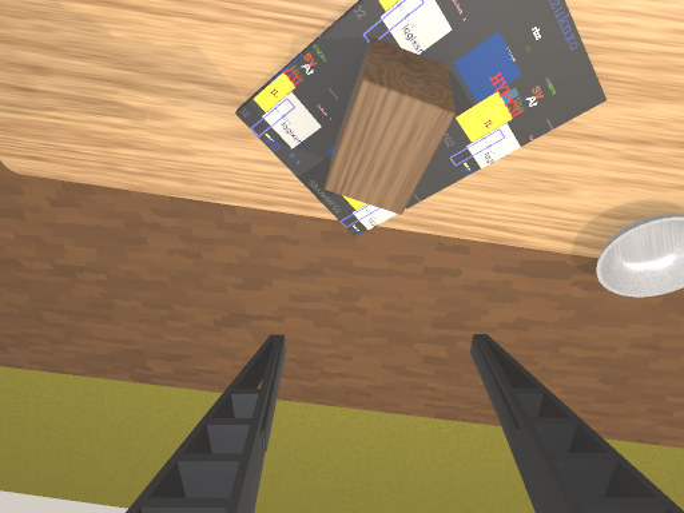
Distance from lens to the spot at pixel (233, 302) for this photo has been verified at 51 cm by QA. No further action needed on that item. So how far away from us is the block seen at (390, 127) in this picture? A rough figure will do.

approx. 24 cm

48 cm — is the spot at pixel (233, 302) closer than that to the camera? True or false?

false

